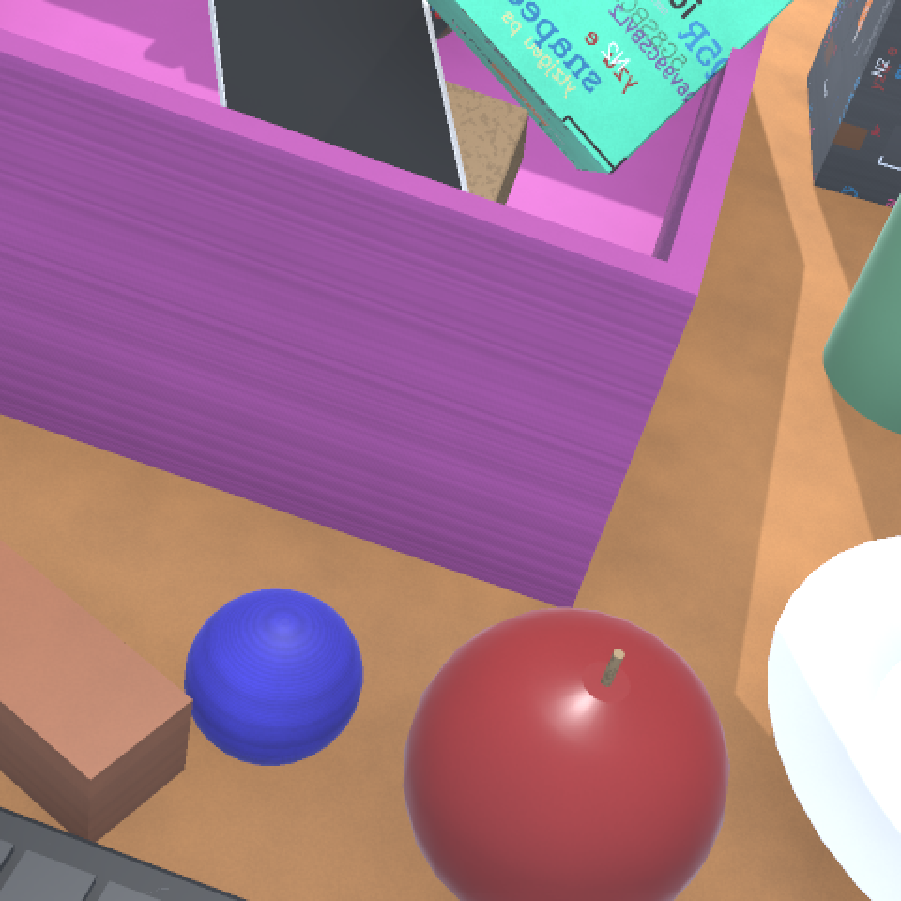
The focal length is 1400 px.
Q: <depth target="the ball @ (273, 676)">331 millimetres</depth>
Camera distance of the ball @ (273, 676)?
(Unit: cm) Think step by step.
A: Depth = 33.1 cm, as given
There's nothing to calculate: the depth is 33.1 cm.
